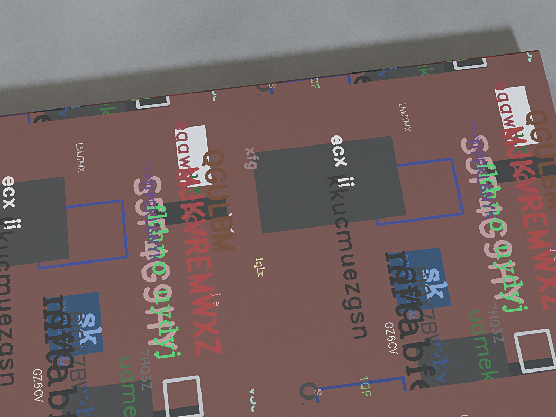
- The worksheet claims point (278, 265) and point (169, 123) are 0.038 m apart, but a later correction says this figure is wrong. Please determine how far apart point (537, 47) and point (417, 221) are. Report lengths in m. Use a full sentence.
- Point (537, 47) and point (417, 221) are 0.072 m apart.
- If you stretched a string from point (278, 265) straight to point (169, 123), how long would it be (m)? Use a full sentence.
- The straight-line distance between point (278, 265) and point (169, 123) is 0.049 m.
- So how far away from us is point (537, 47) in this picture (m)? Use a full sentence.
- In camera coordinates, point (537, 47) has a depth of 0.353 m.
